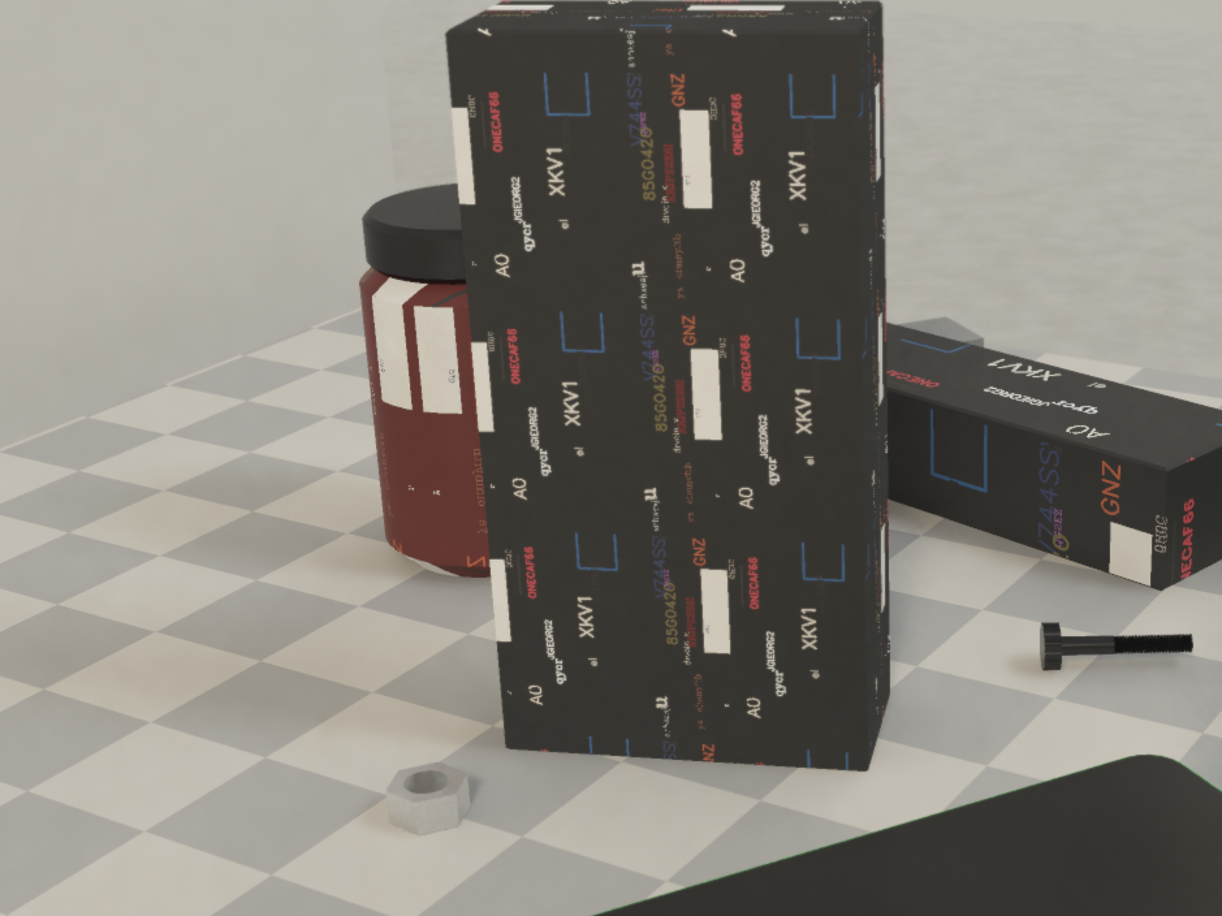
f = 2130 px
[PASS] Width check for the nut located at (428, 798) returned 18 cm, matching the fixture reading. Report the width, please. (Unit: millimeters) 18 cm can't be right. It looks like about 18 millimetres.
